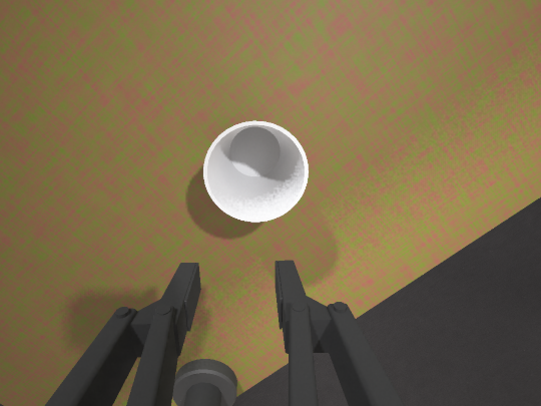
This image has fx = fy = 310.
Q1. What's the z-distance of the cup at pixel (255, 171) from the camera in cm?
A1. ~34.1 cm

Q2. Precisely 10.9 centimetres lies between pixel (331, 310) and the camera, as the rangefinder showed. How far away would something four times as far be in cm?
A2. 43.6 cm

